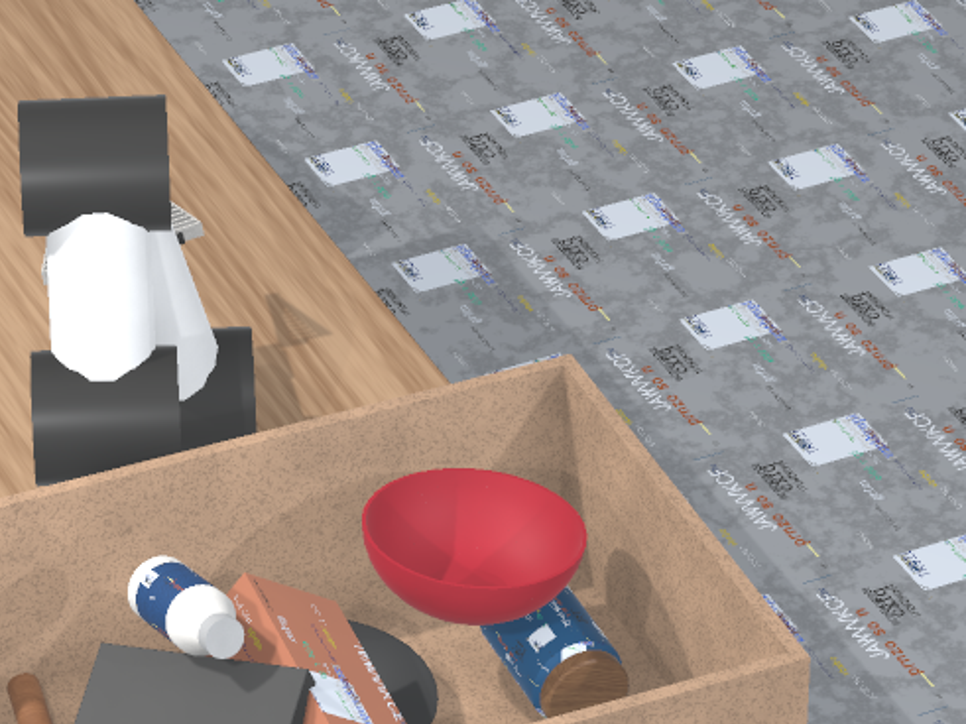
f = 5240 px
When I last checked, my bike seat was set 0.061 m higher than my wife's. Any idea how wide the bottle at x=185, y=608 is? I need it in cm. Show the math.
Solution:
Depth ≈ 368.7 cm
Edge pixels: (167, 636), (207, 583)
Apparent size = √((207 - 167)² + (636 - 583)²) = 66 px
Physical size = depth × apparent size / focal length = 368.7 × 66 / 5240 = 4.6 cm
